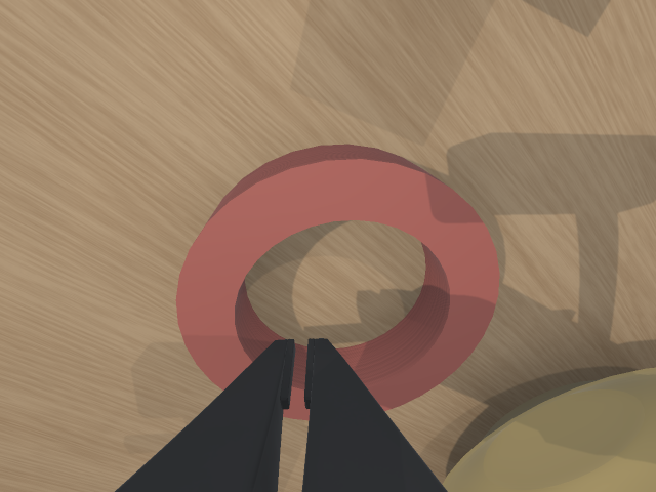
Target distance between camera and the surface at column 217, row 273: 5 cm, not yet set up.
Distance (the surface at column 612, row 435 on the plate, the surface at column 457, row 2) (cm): 27
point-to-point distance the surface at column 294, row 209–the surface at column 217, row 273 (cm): 3
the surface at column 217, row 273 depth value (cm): 10
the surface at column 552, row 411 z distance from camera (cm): 18
